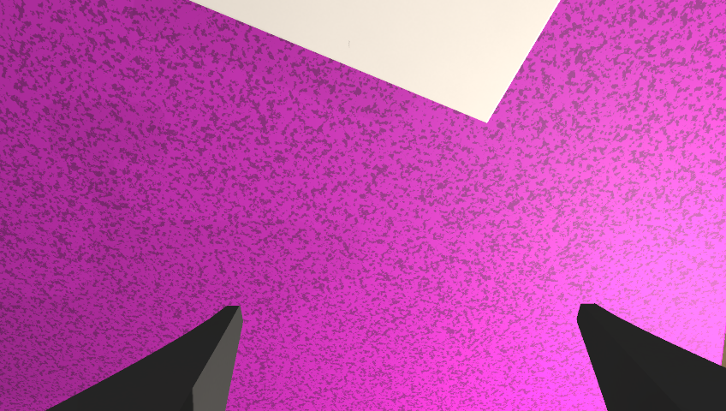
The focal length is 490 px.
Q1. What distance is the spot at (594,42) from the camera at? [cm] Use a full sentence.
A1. The distance from the camera to the spot at (594,42) is 23.1 cm.

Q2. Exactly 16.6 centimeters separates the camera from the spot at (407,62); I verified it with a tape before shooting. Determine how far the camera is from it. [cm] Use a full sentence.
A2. The camera is separated from the spot at (407,62) by 16.6 cm.

